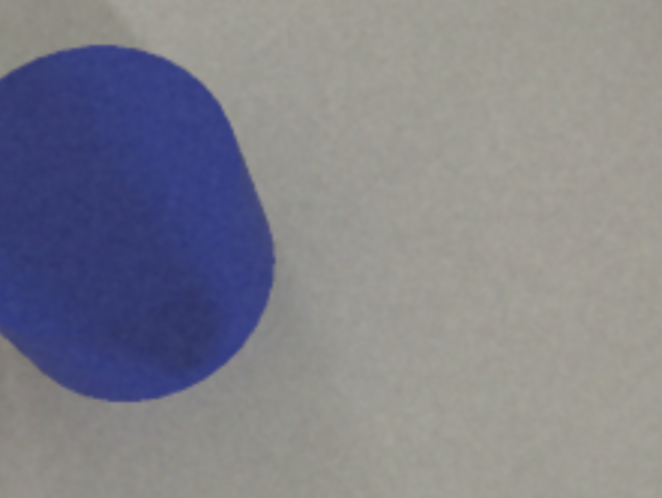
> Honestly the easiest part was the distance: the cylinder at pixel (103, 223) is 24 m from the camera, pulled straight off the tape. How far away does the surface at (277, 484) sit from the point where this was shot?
I'd say 25.8 centimeters.
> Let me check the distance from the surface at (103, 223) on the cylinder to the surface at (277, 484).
Around 6.6 centimeters.
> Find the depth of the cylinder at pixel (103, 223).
About 23.7 centimeters, going by the photo. Is 24 m a typo?
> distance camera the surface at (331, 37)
Around 29.9 centimeters.
